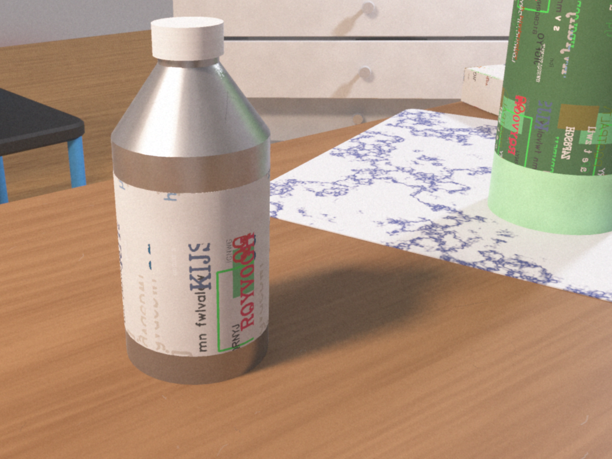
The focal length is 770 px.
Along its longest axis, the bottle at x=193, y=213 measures 160 millimetres.
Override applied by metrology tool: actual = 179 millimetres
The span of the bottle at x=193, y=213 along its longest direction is 179 millimetres.
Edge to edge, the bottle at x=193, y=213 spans 74 millimetres.
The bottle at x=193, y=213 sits 351 millimetres from the camera.
